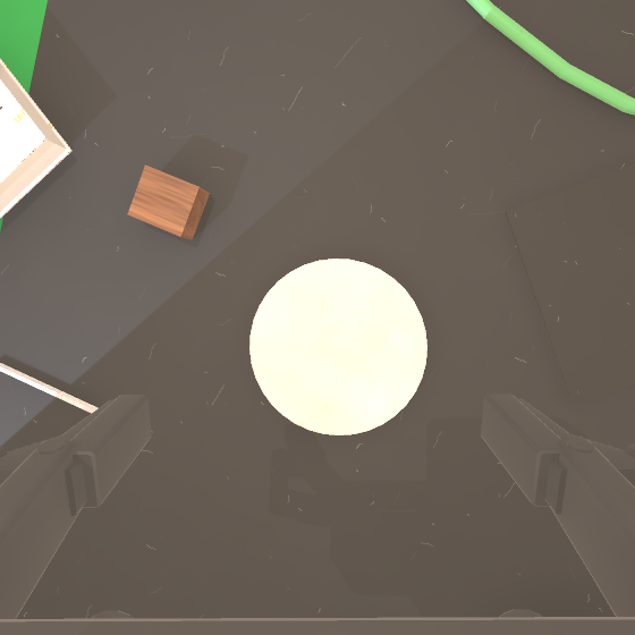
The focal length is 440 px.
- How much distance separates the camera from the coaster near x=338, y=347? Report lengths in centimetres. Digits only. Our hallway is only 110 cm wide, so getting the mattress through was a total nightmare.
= 21.7
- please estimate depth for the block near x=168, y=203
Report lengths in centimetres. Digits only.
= 21.2
